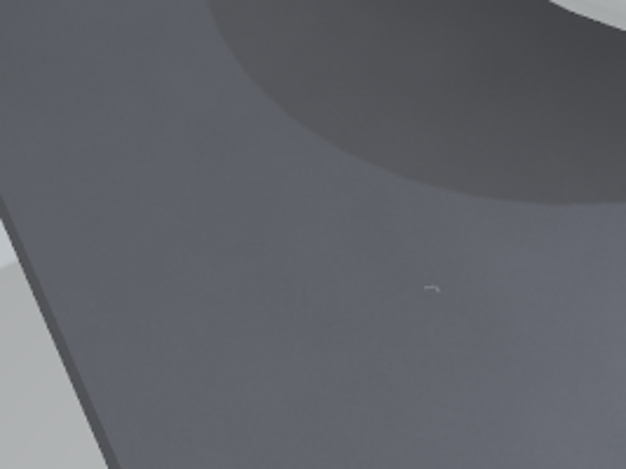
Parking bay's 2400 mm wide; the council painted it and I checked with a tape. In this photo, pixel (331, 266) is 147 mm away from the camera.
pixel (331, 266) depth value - 147 mm
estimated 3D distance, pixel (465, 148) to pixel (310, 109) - 26 mm
